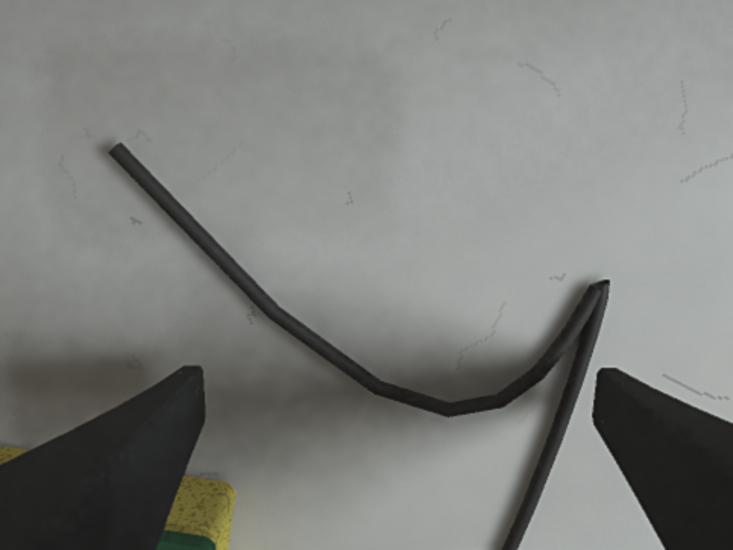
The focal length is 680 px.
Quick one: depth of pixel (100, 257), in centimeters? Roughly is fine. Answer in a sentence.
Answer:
The camera sees pixel (100, 257) at a depth of 16 centimetres.
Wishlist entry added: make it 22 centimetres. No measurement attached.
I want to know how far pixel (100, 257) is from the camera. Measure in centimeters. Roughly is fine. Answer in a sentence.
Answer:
Relative to the camera, pixel (100, 257) sits at a depth of 16 centimetres.
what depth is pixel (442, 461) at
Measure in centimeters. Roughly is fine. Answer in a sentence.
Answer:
The range from the camera to pixel (442, 461) is 17 centimetres.
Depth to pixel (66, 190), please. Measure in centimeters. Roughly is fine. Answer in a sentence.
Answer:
Relative to the camera, pixel (66, 190) sits at a depth of 15 centimetres.
